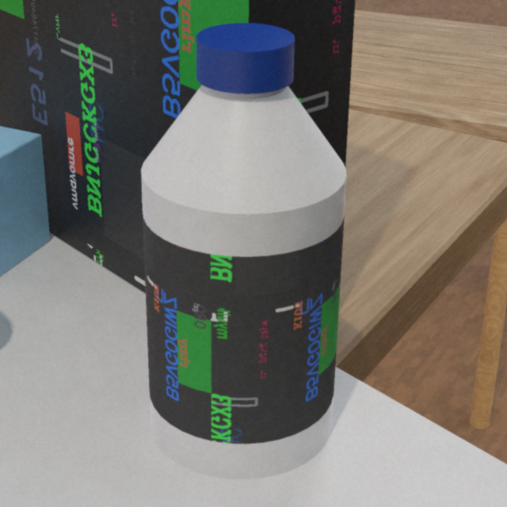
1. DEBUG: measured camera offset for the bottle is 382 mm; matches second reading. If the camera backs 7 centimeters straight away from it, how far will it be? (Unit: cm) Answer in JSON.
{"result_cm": 45.2}
